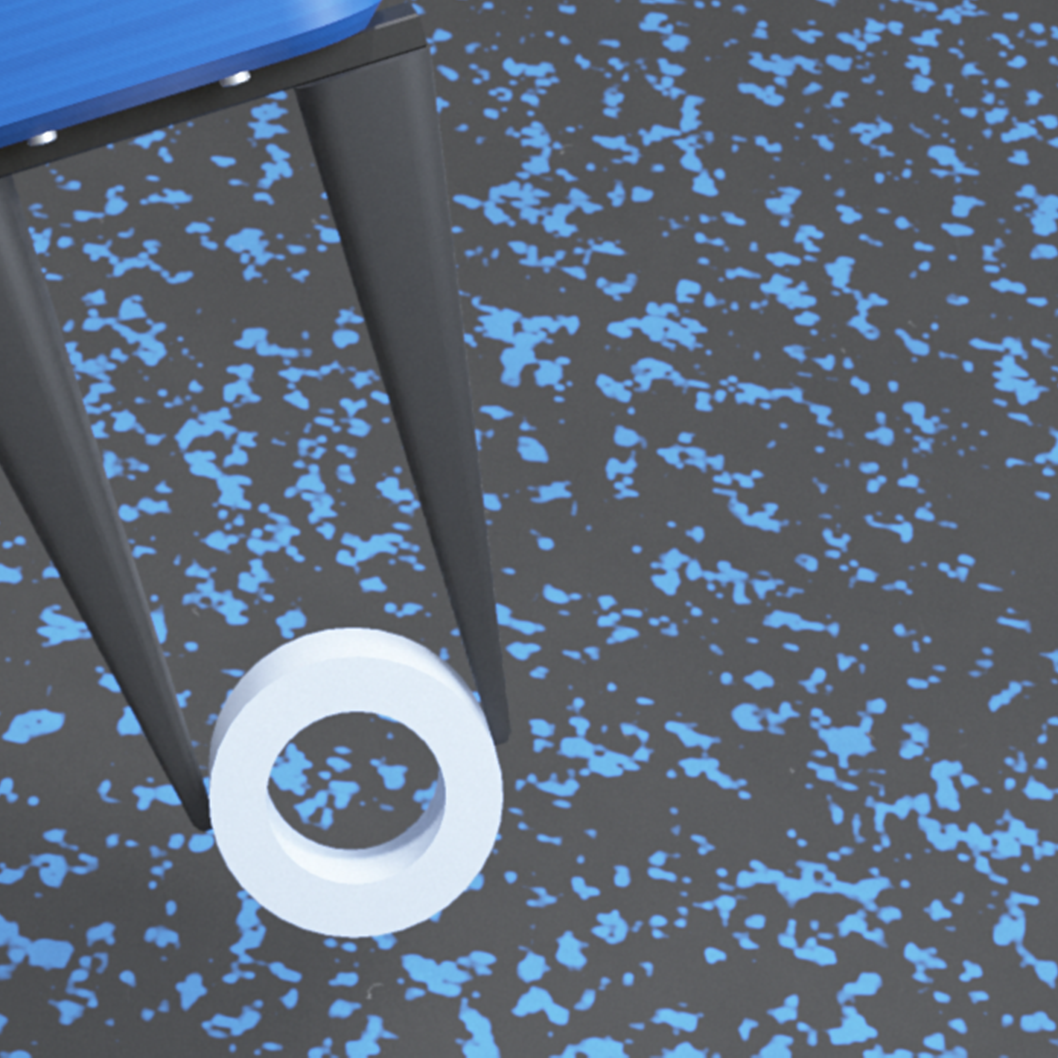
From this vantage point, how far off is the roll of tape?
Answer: 693 millimetres
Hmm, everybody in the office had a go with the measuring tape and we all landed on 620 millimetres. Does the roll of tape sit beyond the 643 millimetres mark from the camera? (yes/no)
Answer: no
